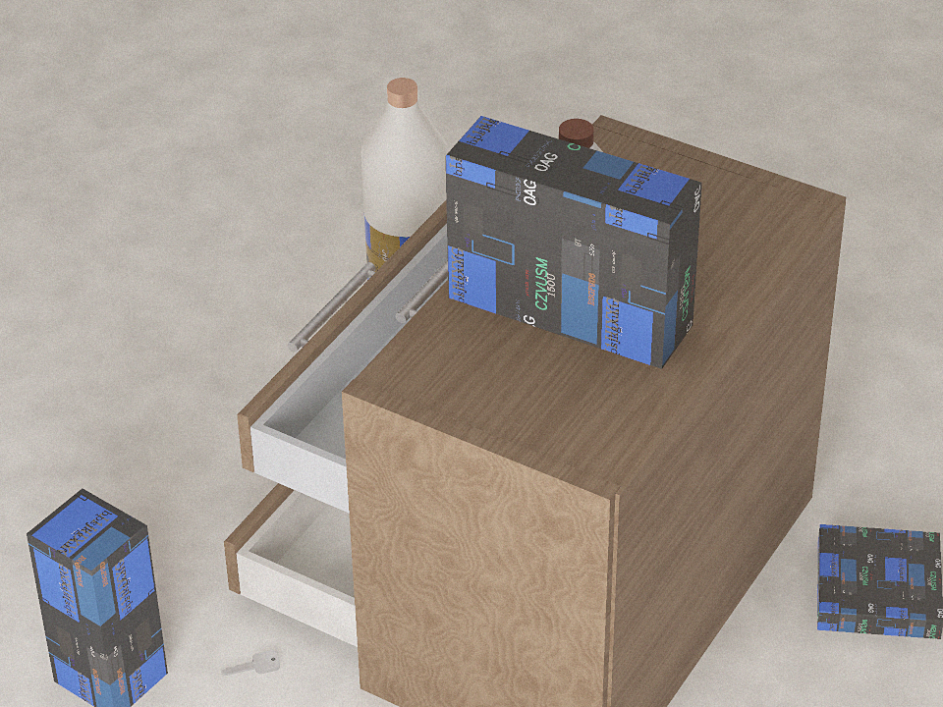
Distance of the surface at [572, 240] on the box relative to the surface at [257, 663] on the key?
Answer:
Approximately 0.55 m
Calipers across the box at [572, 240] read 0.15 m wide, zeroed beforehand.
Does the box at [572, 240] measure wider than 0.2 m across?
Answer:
No
